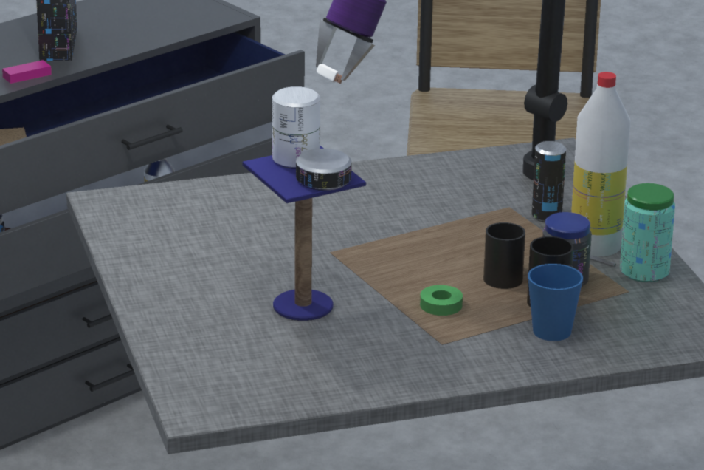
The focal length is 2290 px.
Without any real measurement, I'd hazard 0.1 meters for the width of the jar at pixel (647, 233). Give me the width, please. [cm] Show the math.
Depth ≈ 373.3 cm
Endpoints: (623, 230), (672, 234)
Span in pixels = √((672 − 623)² + (234 − 230)²) = 49 px
True span = depth × span in pixels ÷ focal length = 373.3 × 49 ÷ 2290 = 8.0 cm
